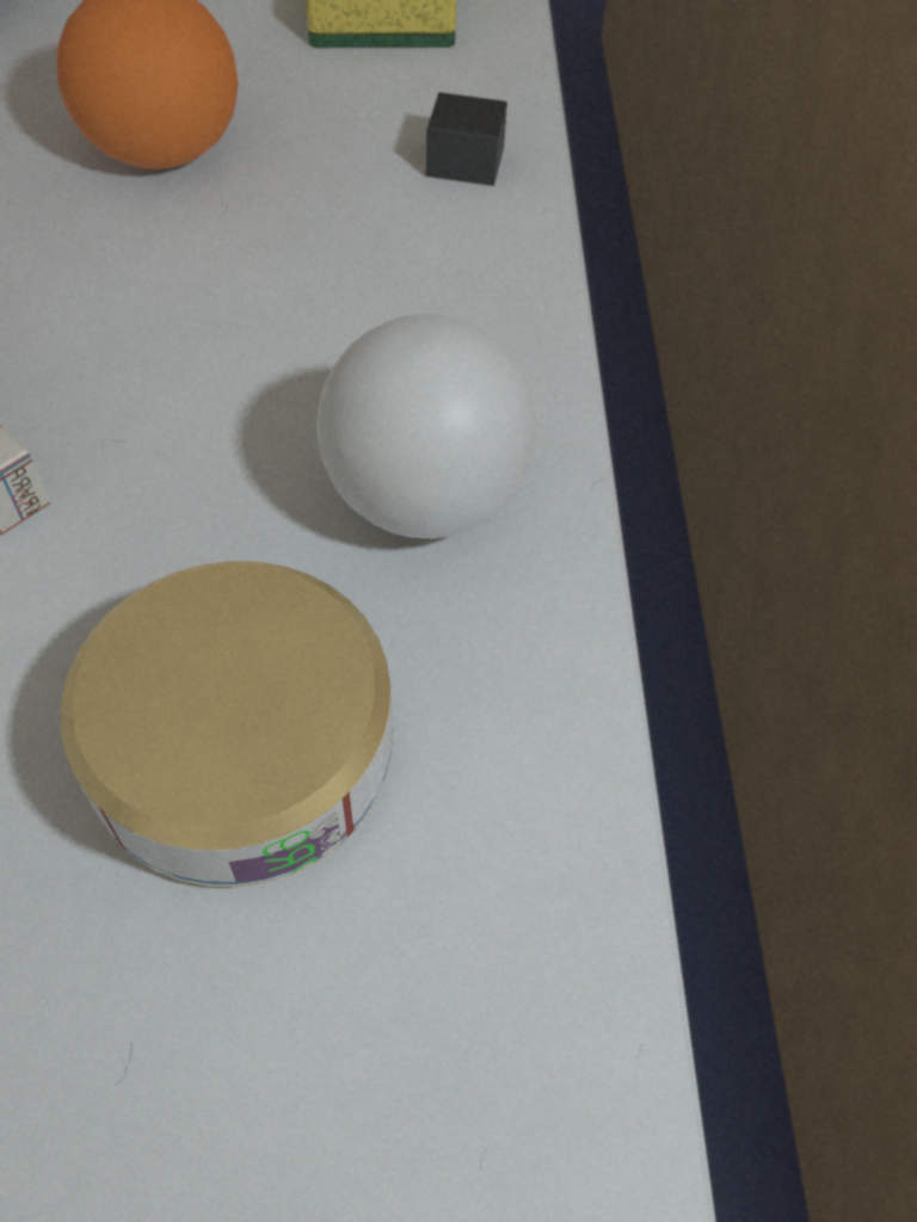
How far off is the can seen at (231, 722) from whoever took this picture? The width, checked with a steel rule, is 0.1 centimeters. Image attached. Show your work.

0.1 centimeters can't be right, so I'll go by the picture.
Real size ≈ 8.4 cm
Opposite edges: (61, 723), (392, 723)
Size in the image = 392 − 61 = 331 px
Focal length ≈ 1160 px
Distance from the camera = focal length × real size / size in the image = 1160 × 8.4 / 331 = 29.4 cm
